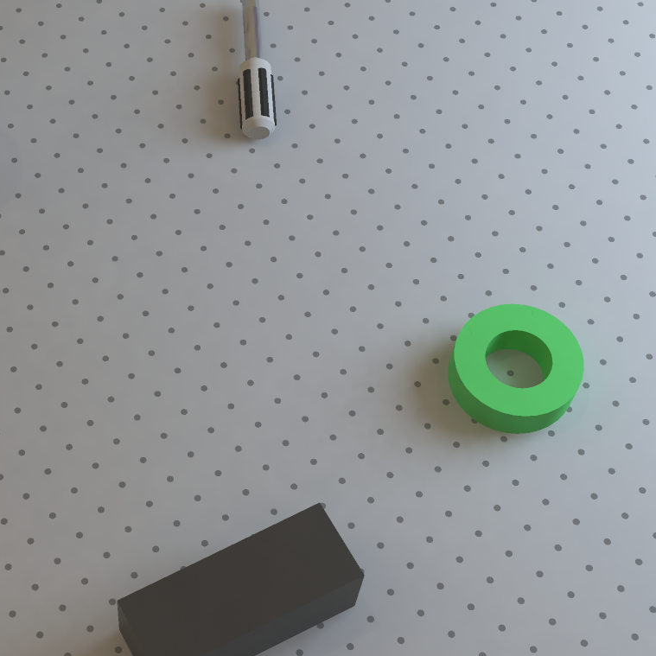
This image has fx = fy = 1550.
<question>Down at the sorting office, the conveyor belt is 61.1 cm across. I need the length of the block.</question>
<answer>About 10.5 cm, I think.</answer>
